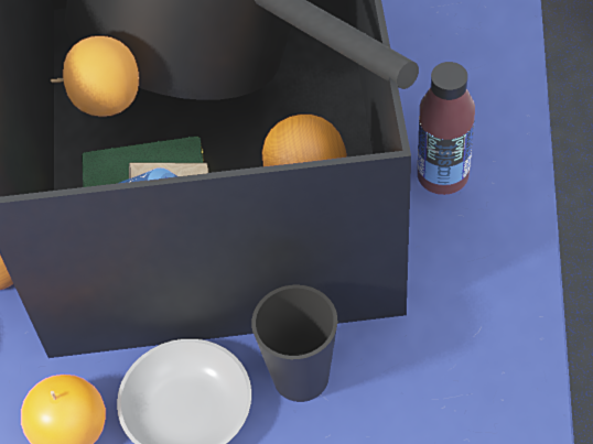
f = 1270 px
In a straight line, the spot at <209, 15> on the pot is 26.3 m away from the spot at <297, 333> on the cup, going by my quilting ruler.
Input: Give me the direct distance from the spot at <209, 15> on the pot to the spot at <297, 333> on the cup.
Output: I think there's been a mix-up: it looks like 26.3 cm, not 26.3 m.
